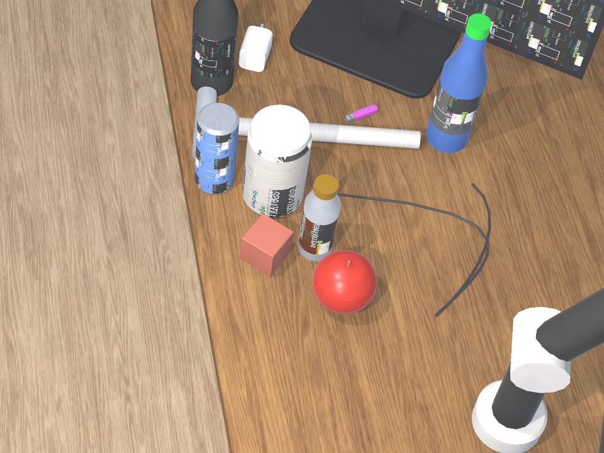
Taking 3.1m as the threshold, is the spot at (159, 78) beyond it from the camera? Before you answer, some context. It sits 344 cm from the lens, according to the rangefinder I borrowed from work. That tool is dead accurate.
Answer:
Yes.
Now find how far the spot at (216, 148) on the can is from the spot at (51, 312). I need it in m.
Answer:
1.04m.
